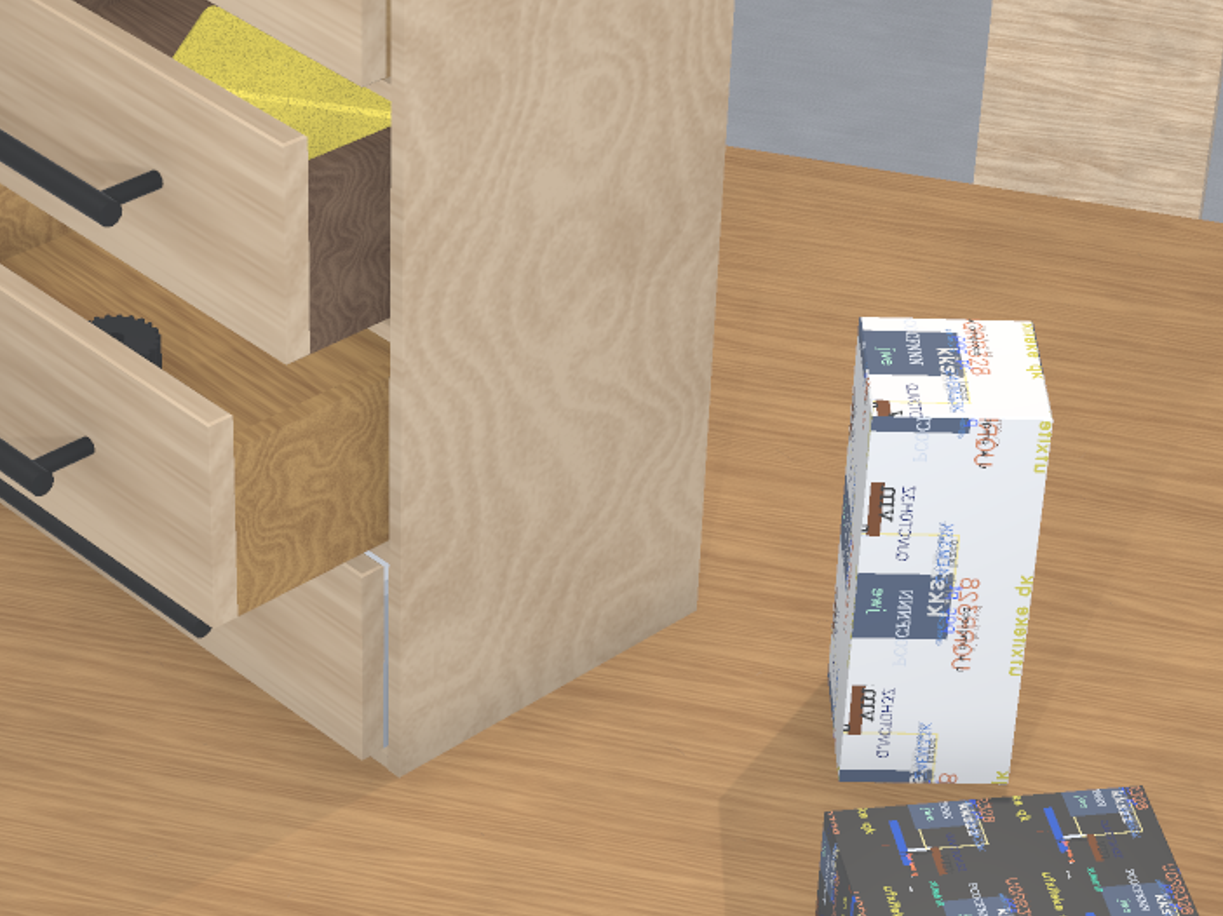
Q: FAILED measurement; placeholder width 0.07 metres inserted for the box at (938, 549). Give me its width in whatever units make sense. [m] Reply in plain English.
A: About 0.08 metres.
